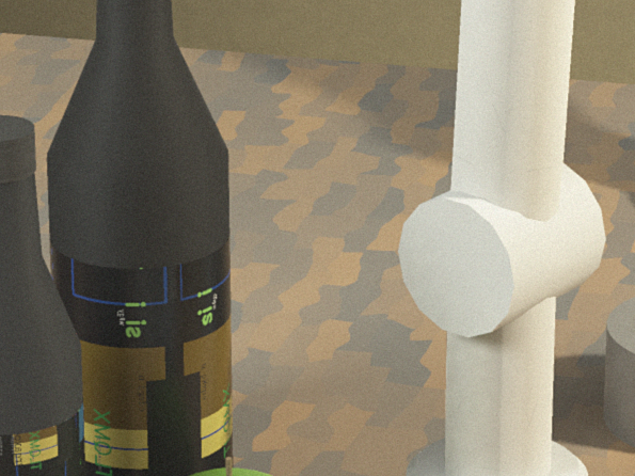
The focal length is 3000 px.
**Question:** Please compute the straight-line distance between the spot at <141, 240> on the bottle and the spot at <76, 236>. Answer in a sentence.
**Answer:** The straight-line distance between the spot at <141, 240> on the bottle and the spot at <76, 236> is 0.03 meters.

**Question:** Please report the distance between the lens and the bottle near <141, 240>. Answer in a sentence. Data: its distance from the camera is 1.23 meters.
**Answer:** The distance between the lens and the bottle near <141, 240> is 1.23 meters.

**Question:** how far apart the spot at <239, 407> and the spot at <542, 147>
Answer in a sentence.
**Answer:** The vector from the spot at <239, 407> to the spot at <542, 147> has a length of 0.28 meters.

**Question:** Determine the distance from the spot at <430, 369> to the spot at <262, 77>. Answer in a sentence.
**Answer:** Going straight from the spot at <430, 369> to the spot at <262, 77> covers 0.46 meters.

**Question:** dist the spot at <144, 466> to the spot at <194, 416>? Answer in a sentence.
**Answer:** Between the spot at <144, 466> and the spot at <194, 416>, the distance is 0.03 meters.

